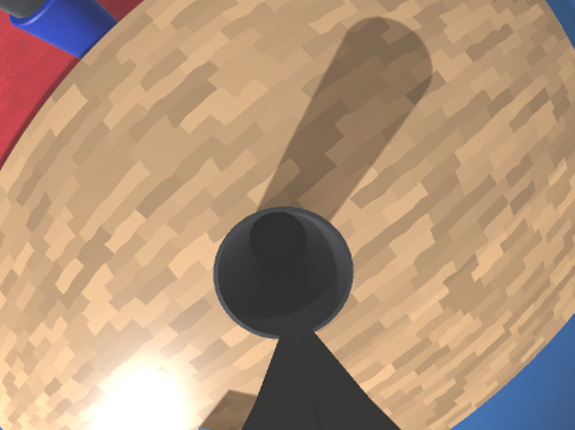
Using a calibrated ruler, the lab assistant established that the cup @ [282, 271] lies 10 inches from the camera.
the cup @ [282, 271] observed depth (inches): 10
